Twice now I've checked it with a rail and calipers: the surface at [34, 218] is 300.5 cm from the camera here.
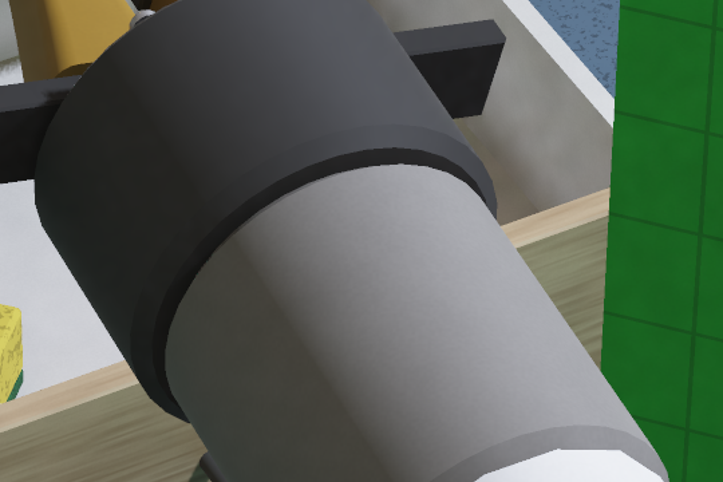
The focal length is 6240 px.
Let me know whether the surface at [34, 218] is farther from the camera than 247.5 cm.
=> yep
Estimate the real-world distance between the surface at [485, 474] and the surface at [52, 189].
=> 14.2 cm
